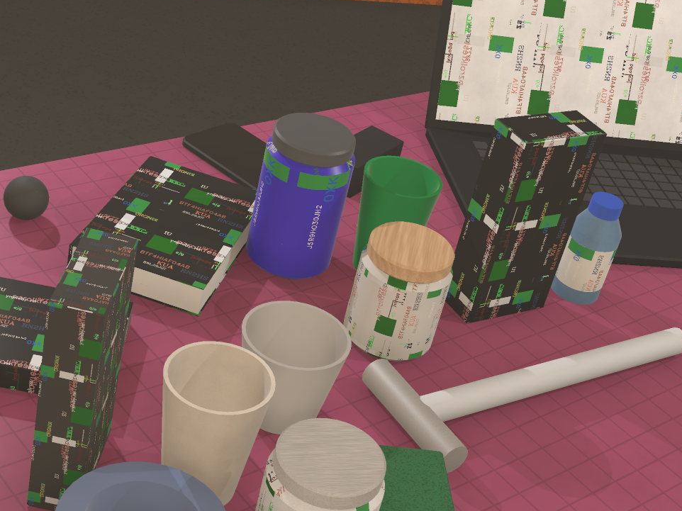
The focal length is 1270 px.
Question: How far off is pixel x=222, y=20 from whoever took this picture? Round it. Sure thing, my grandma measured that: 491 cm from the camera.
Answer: You said it's 491 cm.

